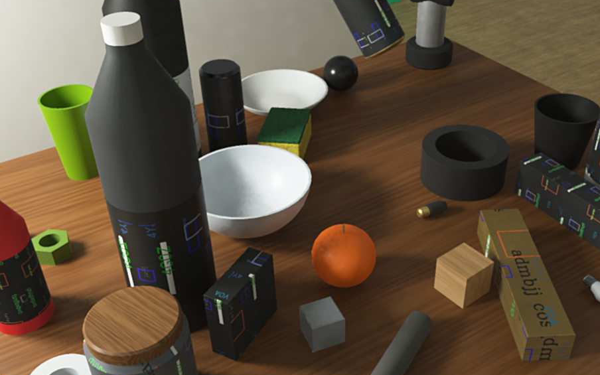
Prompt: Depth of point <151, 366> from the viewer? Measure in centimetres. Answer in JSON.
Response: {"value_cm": 54.2}

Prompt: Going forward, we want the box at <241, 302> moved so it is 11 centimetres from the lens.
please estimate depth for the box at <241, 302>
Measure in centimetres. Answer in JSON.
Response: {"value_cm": 63.6}

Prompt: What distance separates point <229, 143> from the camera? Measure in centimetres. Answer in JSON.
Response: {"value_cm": 92.3}

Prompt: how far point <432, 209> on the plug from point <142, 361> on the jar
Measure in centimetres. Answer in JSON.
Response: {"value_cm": 41.4}

